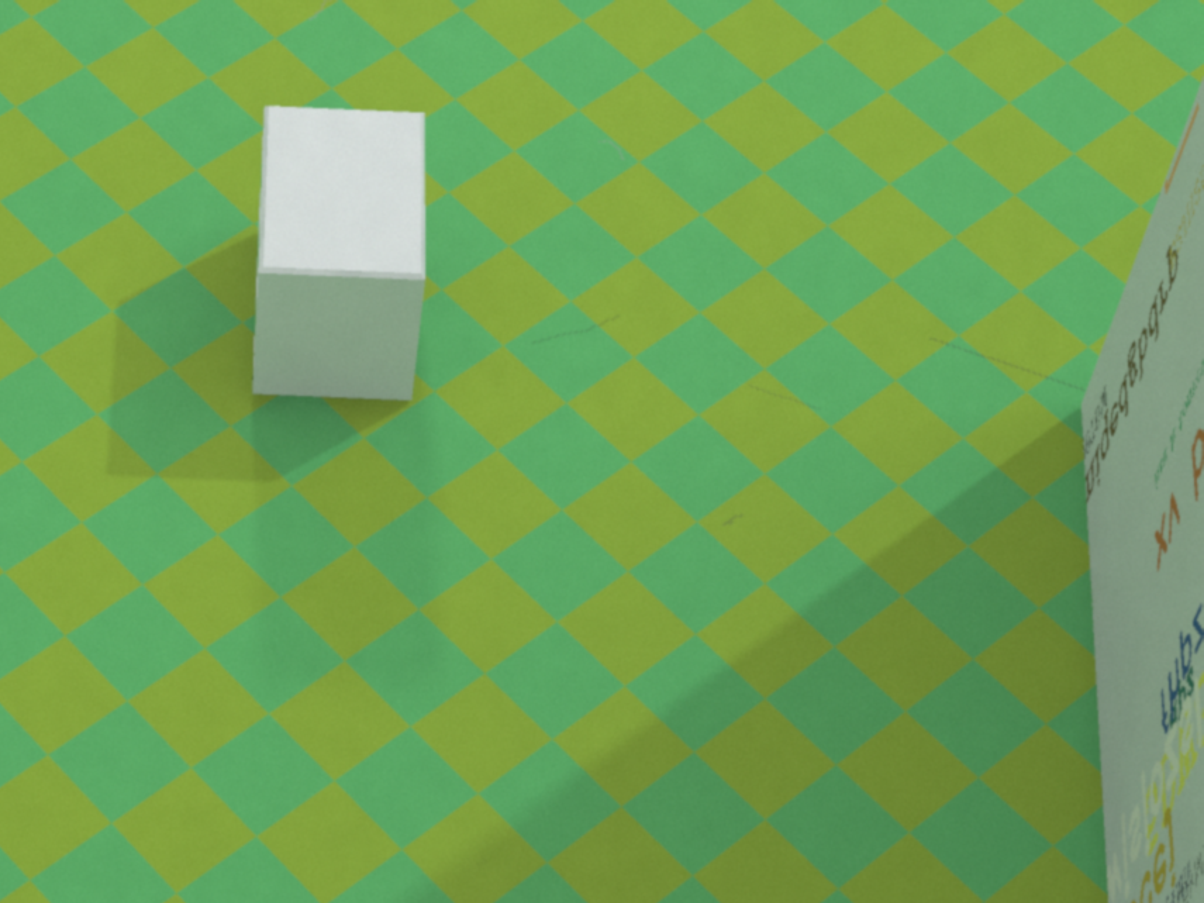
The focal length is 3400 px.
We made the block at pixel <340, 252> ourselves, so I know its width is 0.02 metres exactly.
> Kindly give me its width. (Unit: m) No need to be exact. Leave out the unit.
0.02
